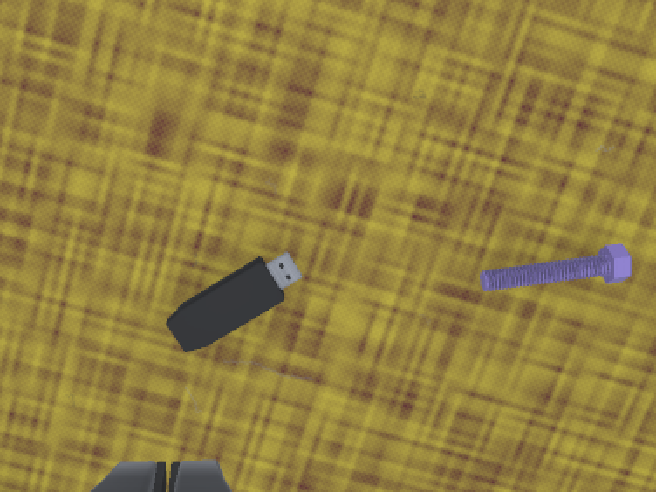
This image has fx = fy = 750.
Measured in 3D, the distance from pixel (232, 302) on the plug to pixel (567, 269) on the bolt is 9 centimetres.
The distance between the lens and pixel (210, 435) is 22 centimetres.
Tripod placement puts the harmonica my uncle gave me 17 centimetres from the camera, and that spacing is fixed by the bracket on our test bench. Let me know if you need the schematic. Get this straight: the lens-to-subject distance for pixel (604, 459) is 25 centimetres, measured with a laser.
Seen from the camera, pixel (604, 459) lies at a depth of 25 centimetres.
